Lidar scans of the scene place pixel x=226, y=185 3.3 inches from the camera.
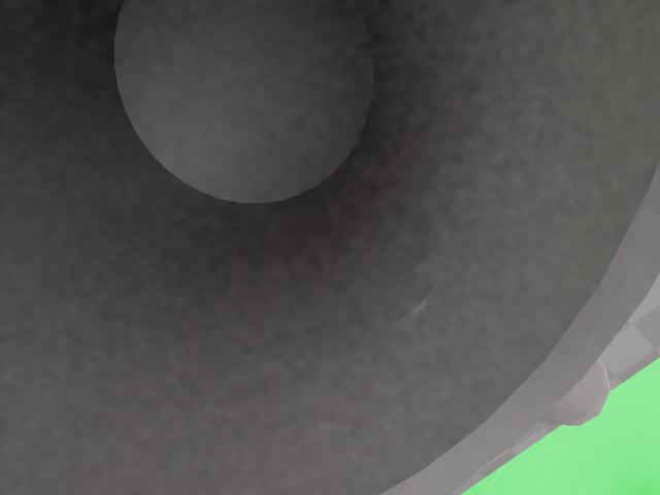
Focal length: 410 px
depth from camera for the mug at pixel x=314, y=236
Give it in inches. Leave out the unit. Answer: 2.4
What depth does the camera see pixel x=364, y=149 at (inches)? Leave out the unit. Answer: 2.9
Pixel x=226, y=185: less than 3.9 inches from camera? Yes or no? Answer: yes
